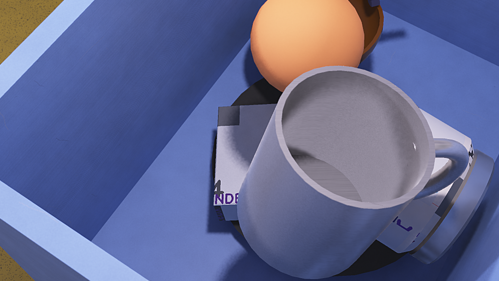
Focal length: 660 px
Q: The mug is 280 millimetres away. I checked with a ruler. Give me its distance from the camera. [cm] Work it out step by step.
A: Depth ≈ 28.0 cm (your figure)
No estimate is needed, so the answer is 28.0 cm.
